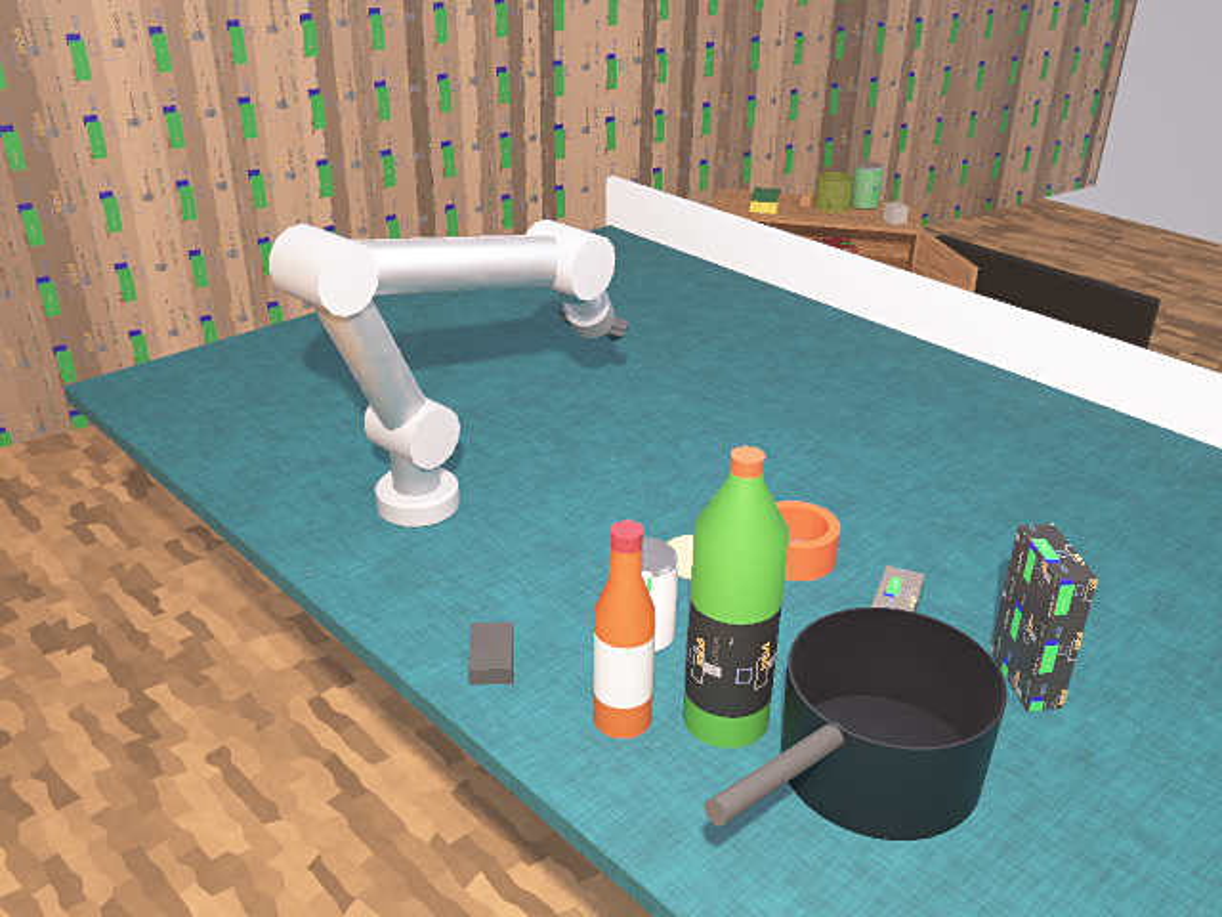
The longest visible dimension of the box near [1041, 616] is 18.1 cm.
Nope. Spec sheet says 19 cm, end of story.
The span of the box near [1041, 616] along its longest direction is 19 cm.
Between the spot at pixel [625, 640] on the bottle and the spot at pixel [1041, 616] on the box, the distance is 44.2 cm.
